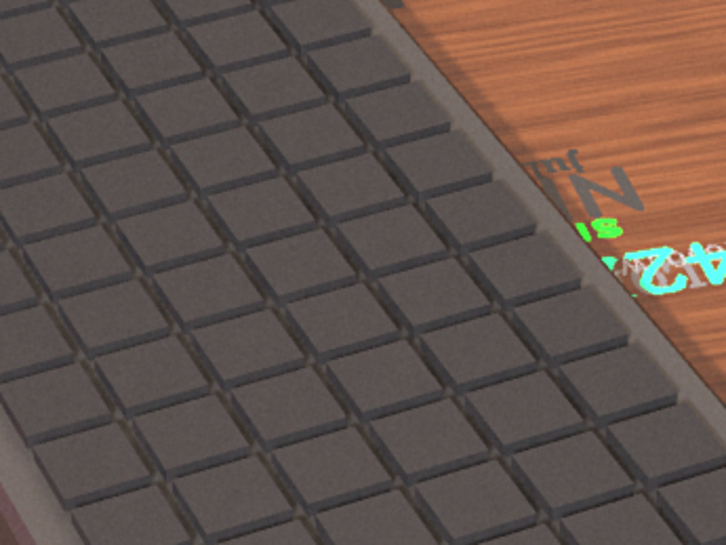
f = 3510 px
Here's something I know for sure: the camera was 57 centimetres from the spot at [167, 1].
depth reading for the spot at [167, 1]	57 centimetres.
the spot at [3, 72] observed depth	56 centimetres.
